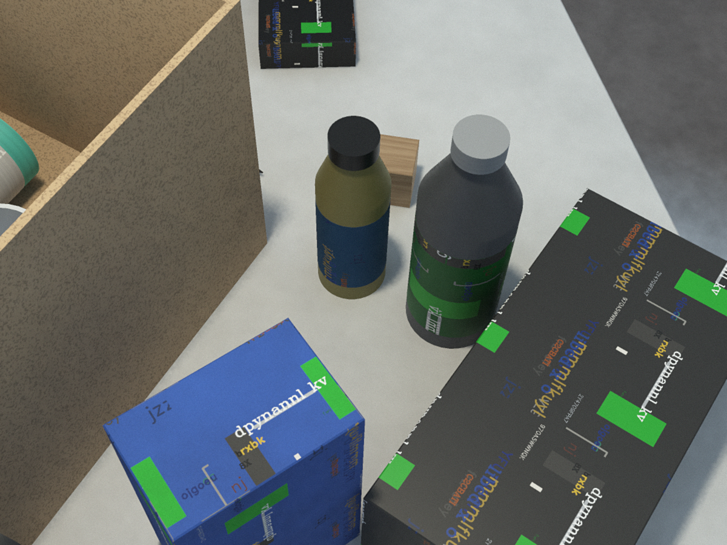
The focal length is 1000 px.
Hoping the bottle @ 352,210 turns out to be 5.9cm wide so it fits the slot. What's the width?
4.5cm
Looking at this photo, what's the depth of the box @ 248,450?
43.6cm
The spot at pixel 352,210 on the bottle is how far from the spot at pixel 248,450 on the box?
19.4cm
